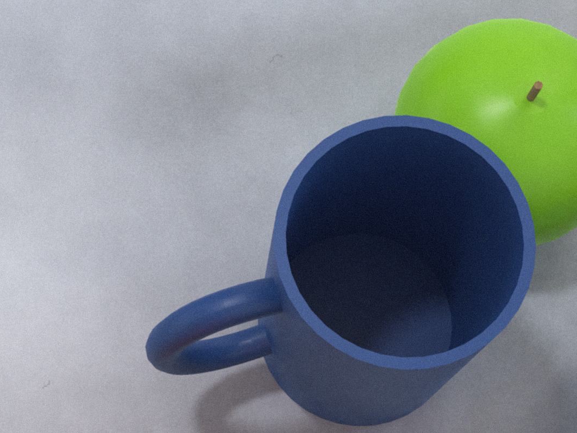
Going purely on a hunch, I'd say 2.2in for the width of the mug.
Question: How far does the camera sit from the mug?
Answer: Close to 18.2in.

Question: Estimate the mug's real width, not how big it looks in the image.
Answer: 2.5in

